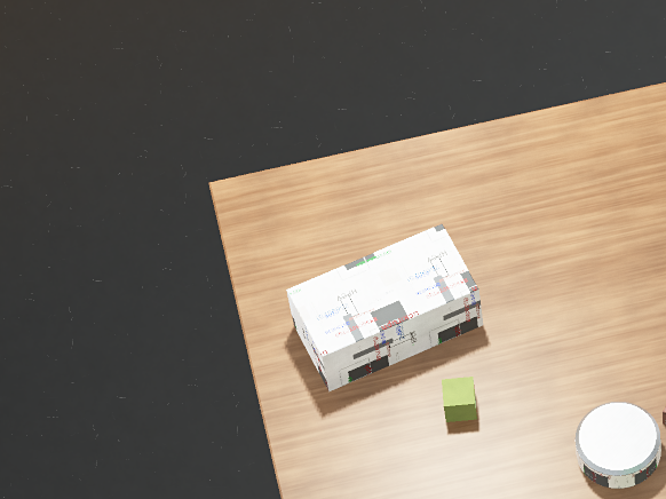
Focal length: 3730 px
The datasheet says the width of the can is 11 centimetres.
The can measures 11 centimetres across.
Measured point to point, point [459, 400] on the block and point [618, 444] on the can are 22 centimetres apart.
